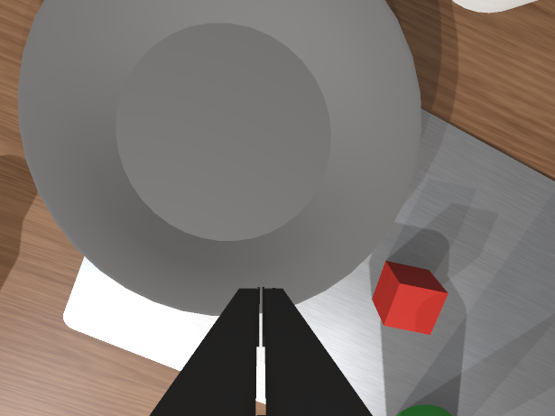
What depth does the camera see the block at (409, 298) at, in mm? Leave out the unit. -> 241
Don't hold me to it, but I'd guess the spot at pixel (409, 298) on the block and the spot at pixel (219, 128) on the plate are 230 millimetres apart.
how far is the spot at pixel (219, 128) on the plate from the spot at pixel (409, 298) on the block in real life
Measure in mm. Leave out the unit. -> 161
